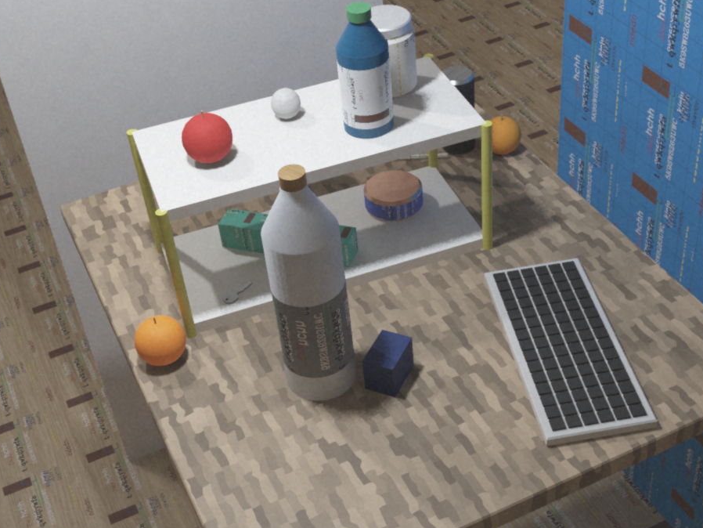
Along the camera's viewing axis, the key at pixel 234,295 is 1.46 m out.
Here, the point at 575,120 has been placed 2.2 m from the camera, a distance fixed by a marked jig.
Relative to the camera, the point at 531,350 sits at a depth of 1.46 m.
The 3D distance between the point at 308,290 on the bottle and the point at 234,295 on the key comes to 0.29 m.
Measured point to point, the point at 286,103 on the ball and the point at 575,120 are 0.85 m apart.
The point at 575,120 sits 2.2 m from the camera.
